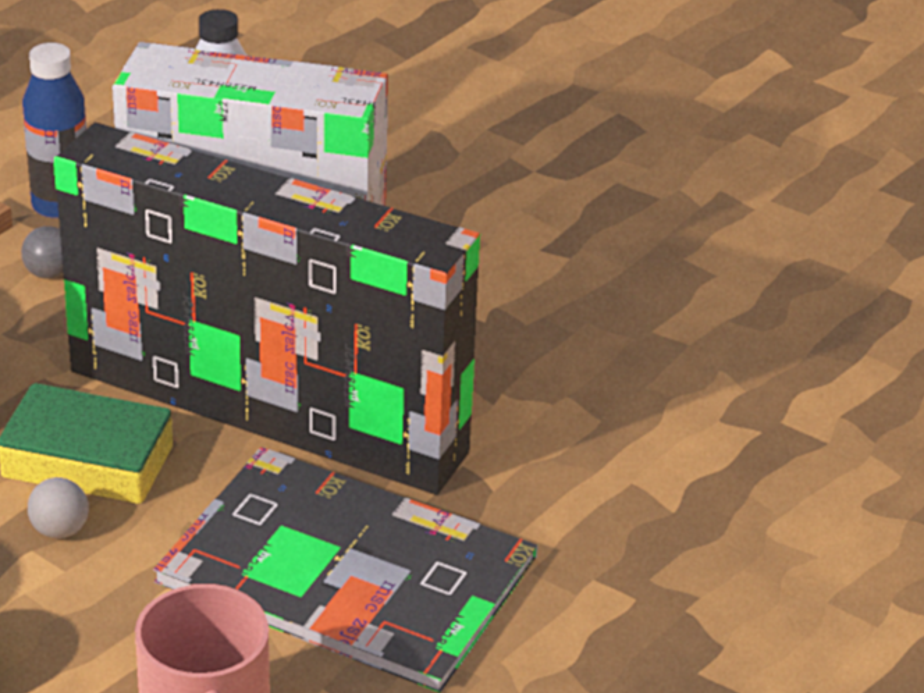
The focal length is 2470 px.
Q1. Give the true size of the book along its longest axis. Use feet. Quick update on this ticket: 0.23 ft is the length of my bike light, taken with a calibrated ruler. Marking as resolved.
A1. Roughly 0.7 ft

